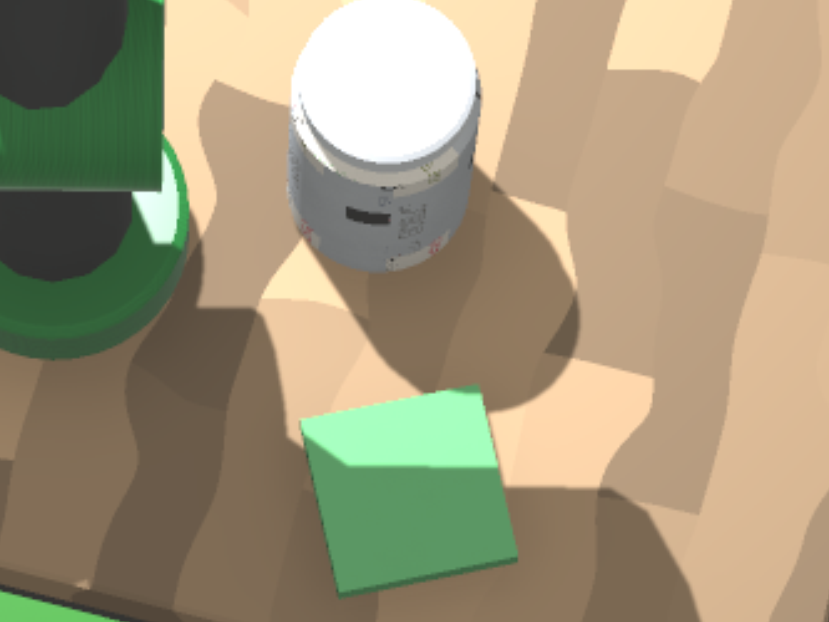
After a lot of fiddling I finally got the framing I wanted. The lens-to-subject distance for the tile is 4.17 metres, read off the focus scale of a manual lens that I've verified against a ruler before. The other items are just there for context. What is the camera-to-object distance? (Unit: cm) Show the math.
Distance from the camera = 417.0 cm (given)
There's nothing to calculate: the depth is 417.0 cm.
